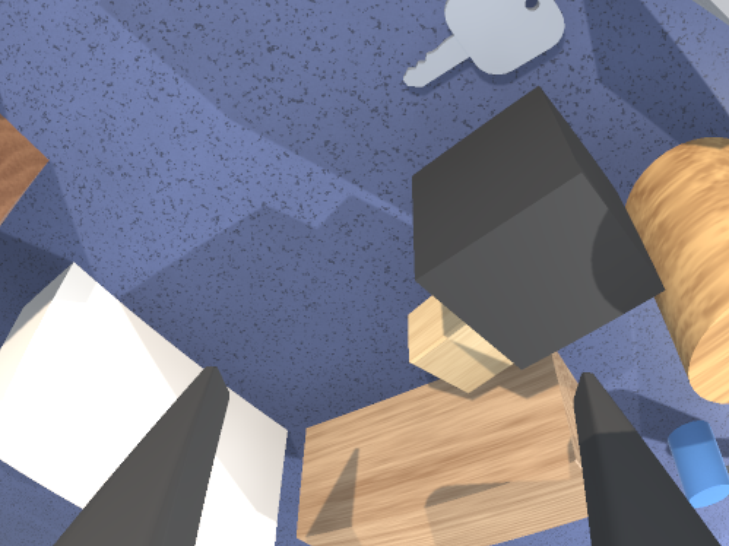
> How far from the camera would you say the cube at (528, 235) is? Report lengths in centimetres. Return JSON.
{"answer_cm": 13.2}
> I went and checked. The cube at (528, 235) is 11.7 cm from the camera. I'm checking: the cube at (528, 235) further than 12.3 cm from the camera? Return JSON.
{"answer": false}
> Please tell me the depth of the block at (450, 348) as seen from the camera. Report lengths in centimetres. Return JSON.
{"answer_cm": 17.3}
